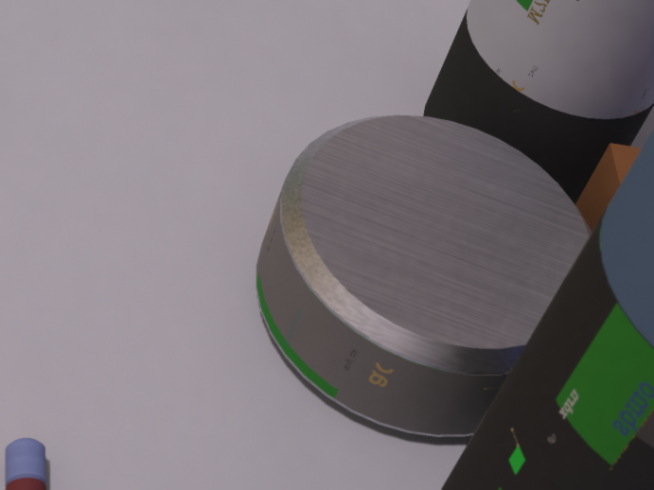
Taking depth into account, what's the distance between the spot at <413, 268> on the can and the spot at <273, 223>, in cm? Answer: ~3.8 centimetres
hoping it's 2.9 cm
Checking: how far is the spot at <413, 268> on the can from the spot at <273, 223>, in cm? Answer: ~3.8 centimetres
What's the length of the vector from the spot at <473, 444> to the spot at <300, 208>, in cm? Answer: ~7.8 centimetres
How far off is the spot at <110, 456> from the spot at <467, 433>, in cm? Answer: ~8.8 centimetres
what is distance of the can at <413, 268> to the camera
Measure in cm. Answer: ~38.3 centimetres
